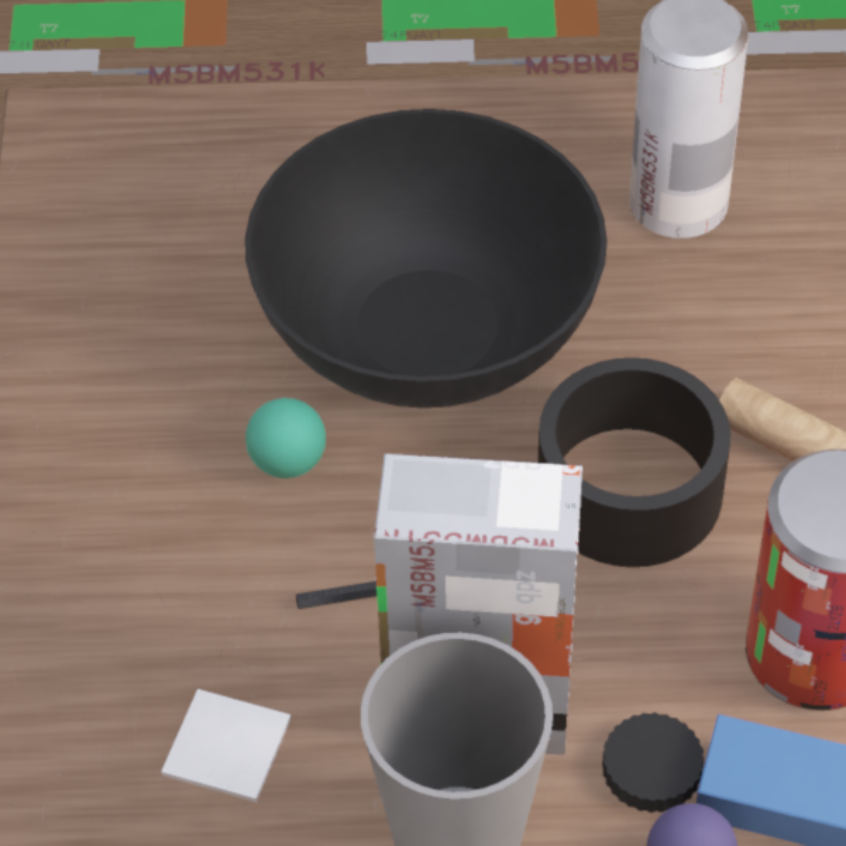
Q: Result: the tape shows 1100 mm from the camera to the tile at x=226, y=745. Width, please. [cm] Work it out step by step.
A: Depth ≈ 110.0 cm (given)
Opposite edges: (179, 731), (272, 758)
Size in the image = √((272 − 179)² + (758 − 731)²) = 97 px
Focal length ≈ 2550 px
Real size = depth × size in the image / focal length = 110.0 × 97 / 2550 = 4.2 cm
